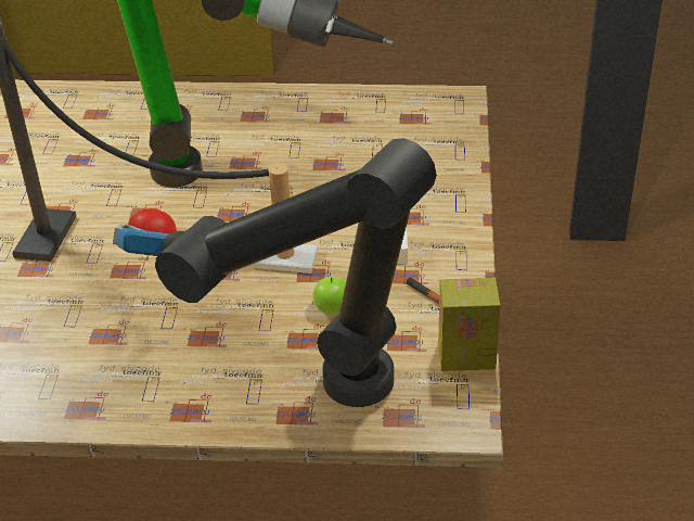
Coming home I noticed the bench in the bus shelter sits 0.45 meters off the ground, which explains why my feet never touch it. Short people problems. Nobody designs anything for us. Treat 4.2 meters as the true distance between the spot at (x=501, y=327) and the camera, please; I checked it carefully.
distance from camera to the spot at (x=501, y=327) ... 4.2 meters
